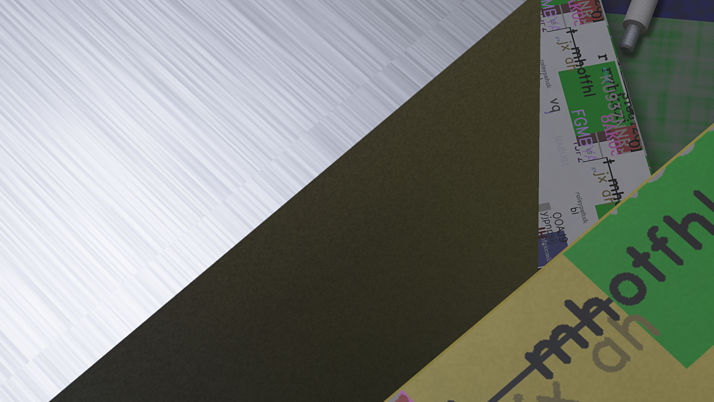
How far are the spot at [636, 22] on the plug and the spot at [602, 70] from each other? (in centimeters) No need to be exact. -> Looks like 5 cm.
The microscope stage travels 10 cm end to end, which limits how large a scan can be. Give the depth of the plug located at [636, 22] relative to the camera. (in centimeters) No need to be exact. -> The camera is 69 cm from the plug located at [636, 22].
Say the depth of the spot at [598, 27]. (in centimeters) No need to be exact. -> It's about 66 cm away.
